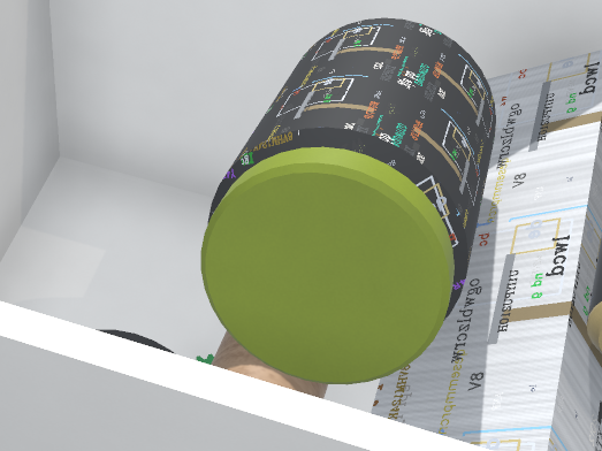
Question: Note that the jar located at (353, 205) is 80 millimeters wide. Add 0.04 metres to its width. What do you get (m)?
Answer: 0.12

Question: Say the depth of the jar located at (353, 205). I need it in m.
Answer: 0.368

